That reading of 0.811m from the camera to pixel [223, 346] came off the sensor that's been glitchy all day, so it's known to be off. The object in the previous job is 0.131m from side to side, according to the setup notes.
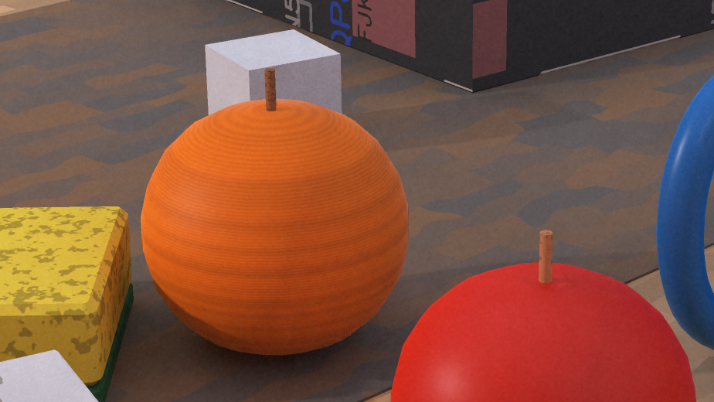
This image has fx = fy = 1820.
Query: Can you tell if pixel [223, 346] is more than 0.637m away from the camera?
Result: no
